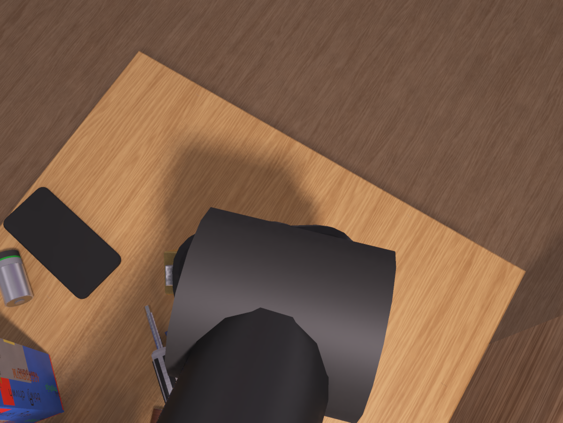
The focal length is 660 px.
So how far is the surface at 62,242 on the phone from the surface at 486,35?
63.9 in
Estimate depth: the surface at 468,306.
31.6 in
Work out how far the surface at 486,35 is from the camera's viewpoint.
79.8 in
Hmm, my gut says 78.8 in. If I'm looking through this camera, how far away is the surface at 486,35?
79.8 in
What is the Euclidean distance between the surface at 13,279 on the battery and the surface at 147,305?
6.3 in
